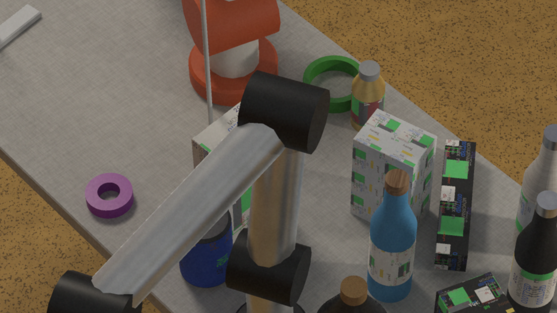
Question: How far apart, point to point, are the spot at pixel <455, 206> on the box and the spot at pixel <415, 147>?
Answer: 14 centimetres

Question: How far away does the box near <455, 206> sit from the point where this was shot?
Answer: 212 centimetres

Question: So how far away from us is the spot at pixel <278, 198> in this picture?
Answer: 180 centimetres

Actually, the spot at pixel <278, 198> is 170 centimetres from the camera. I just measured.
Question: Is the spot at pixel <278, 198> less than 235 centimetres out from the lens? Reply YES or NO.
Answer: YES

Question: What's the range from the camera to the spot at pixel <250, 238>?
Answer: 175 centimetres

